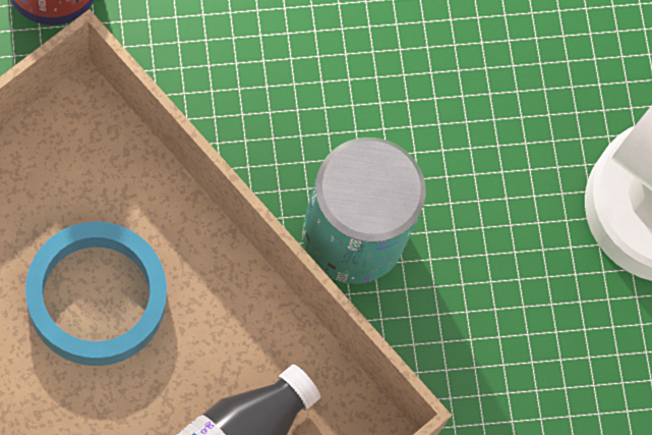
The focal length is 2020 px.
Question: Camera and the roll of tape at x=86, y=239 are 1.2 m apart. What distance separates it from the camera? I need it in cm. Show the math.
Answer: Depth = 120.0 cm (from the question)
There's nothing to calculate: the depth is 120.0 cm.
